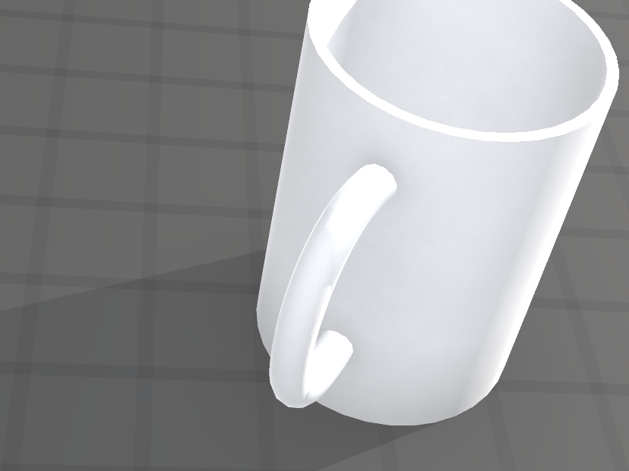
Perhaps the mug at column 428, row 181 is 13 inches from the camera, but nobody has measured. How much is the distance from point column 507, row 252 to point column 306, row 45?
2.8 inches

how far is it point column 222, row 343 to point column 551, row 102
4.6 inches

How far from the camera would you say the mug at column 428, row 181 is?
11 inches

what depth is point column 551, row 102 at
13 inches

